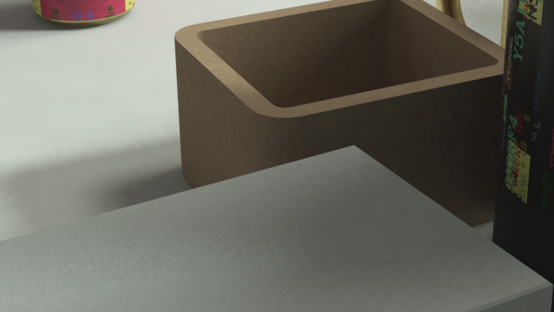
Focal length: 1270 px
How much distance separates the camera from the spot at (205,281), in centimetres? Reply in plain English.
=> That's 32.9 cm.
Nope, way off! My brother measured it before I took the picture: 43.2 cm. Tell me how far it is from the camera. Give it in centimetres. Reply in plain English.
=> 43.2 cm, as you mentioned.
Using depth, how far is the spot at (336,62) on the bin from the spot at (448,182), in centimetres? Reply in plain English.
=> It comes to 11.3 cm.
